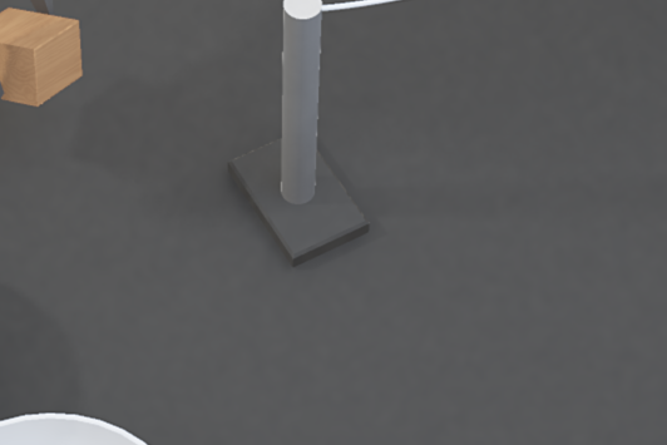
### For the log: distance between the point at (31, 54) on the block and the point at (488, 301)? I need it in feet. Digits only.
1.1

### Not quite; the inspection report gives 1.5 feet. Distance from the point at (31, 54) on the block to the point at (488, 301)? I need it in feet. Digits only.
1.5

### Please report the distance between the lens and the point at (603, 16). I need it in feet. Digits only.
6.6

